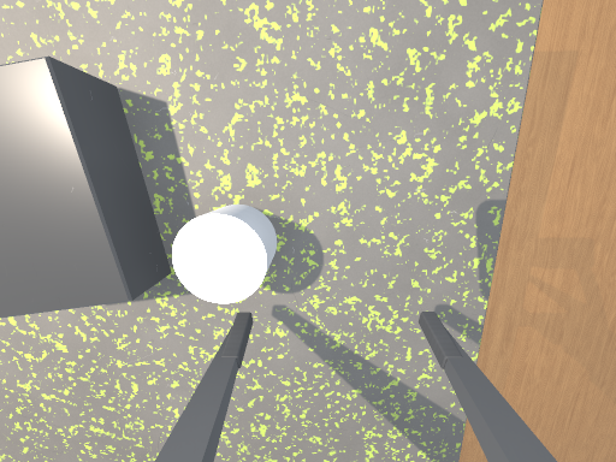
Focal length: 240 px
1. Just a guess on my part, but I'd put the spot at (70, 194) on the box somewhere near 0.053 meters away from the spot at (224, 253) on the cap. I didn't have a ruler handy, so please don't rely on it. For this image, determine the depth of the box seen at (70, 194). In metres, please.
The camera sees the box seen at (70, 194) at a depth of 0.086 meters.
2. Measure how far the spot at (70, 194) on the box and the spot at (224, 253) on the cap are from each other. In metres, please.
From the spot at (70, 194) on the box to the spot at (224, 253) on the cap it is 0.057 meters.
